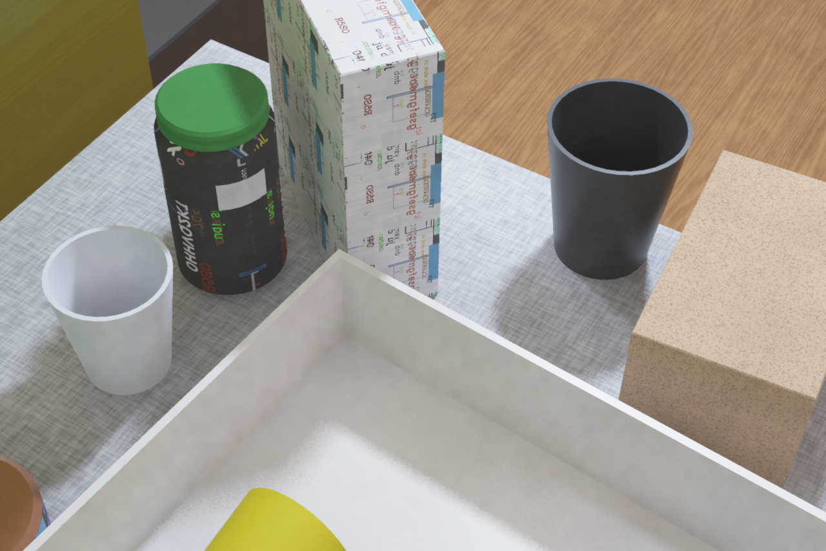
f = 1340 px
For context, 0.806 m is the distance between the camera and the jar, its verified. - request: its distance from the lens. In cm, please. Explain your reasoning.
Depth = 80.6 cm (your figure)
No estimate is needed, so the answer is 80.6 cm.
